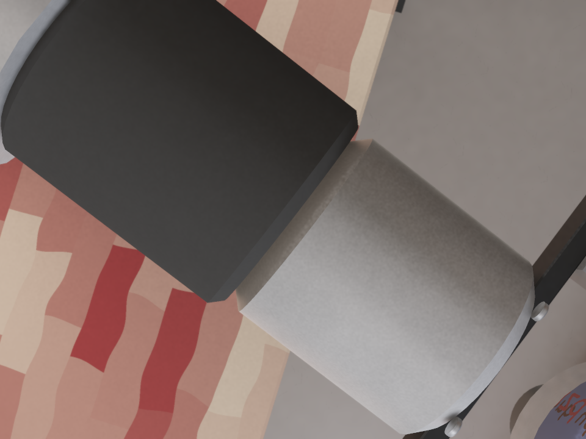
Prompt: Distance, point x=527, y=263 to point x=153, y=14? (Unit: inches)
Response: approximately 4.2 inches

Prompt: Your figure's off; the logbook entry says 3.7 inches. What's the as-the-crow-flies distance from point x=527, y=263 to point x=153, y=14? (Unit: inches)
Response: 3.7 inches

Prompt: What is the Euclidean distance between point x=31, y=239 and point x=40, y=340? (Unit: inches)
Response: approximately 2.3 inches

